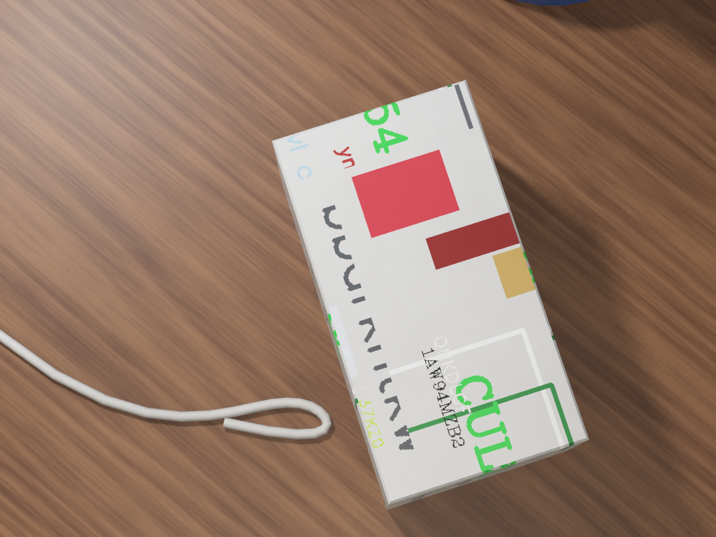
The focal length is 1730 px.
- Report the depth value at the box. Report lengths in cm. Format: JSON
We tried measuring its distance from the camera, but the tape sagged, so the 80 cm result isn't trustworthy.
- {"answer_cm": 56.3}
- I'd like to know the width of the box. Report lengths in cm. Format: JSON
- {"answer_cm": 6.8}
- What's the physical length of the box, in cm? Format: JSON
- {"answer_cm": 12.6}
